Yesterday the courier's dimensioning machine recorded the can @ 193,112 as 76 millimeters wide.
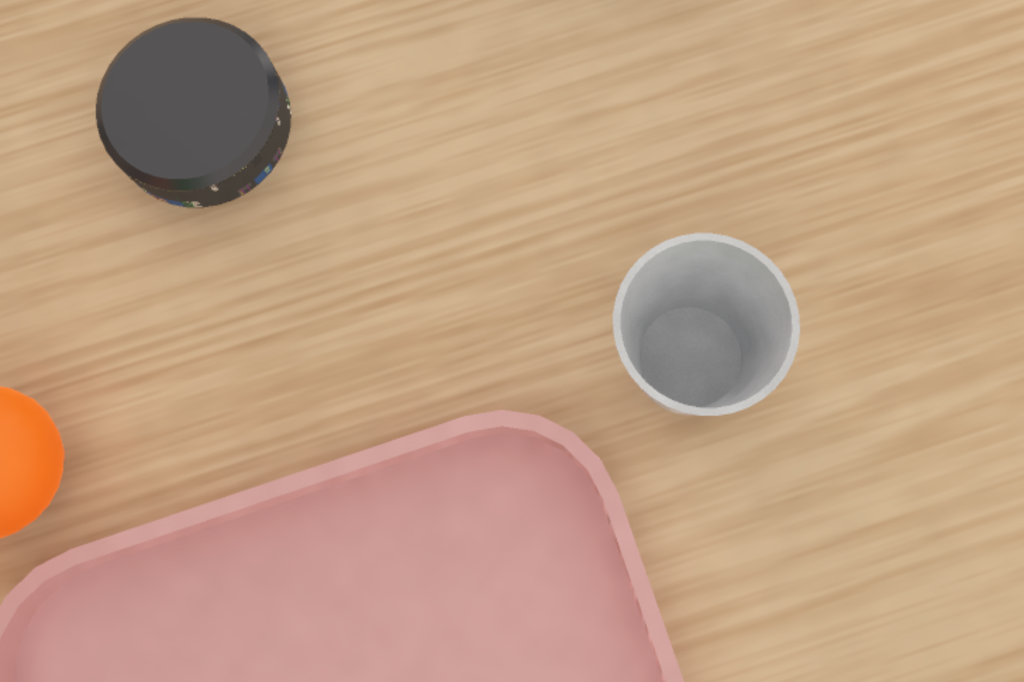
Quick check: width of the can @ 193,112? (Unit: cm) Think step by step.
True size = 7.6 cm, as given
There's nothing to calculate: the width is 7.6 cm.
